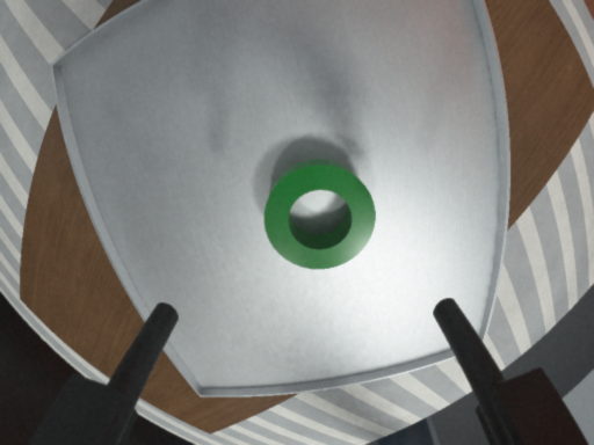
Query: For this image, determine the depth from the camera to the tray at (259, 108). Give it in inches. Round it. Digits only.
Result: 5
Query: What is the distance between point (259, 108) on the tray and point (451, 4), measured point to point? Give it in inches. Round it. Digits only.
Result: 5
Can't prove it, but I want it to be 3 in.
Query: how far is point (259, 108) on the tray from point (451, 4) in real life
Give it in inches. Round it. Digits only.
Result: 5
